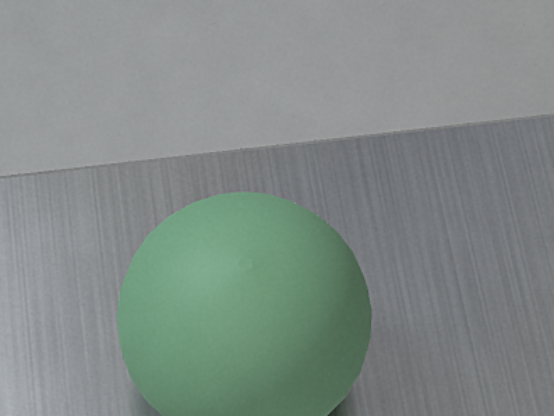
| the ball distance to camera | 28.1 cm. |
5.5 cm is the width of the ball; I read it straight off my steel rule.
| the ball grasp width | 5.5 cm. |
